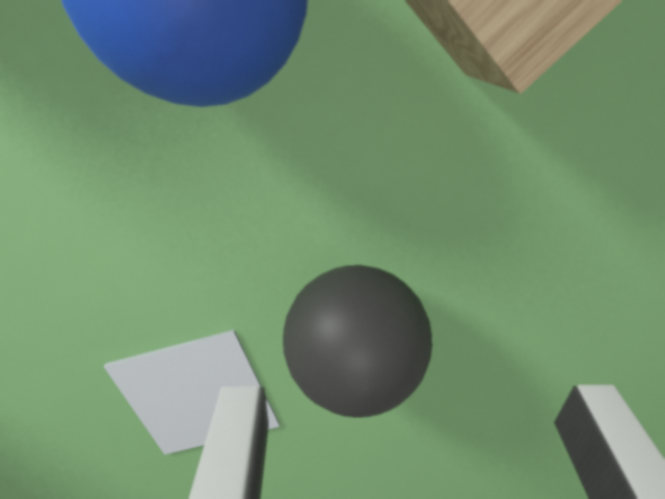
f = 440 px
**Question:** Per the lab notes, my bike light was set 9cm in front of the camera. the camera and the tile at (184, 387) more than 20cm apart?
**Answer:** yes

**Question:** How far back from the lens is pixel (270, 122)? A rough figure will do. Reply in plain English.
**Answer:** Maybe 19cm.

